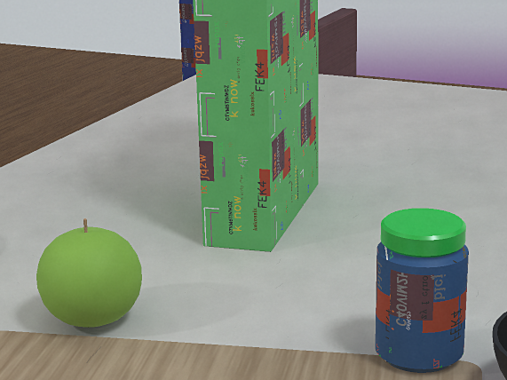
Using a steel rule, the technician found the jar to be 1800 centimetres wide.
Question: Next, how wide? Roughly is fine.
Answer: I think there's been a mix-up: it looks like 6 centimetres, not 1800 centimetres.

